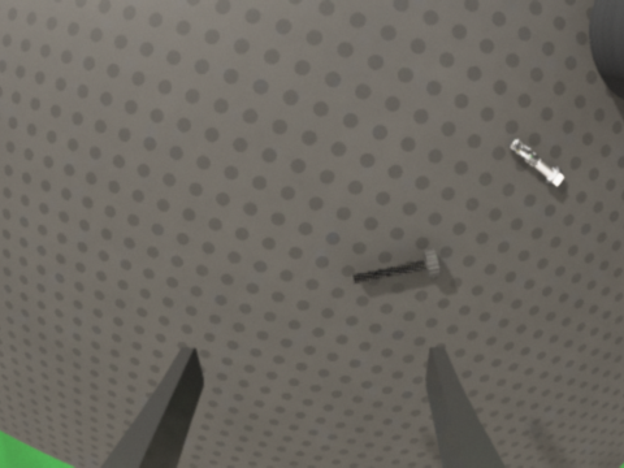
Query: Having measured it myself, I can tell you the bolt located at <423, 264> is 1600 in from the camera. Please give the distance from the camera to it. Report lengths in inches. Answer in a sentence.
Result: About 8.2 in, going by the photo. Is 1600 in a typo?
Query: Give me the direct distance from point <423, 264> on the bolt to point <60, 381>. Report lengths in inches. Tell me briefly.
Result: Estimated: 10.6 in.
